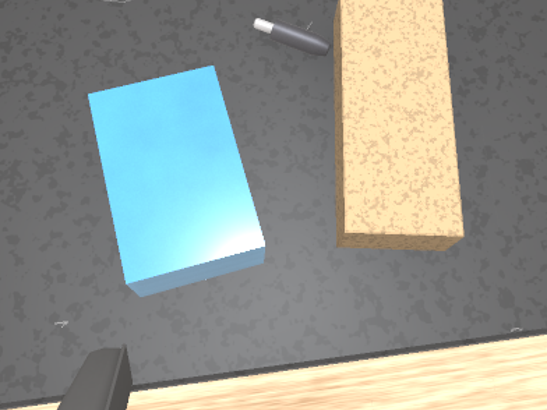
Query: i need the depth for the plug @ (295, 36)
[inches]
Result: Approximately 12.1 inches
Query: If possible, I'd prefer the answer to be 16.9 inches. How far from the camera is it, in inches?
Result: Approximately 12.1 inches
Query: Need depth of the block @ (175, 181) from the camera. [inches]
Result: Approximately 10.1 inches
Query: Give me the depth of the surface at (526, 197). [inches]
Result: Approximately 11.8 inches
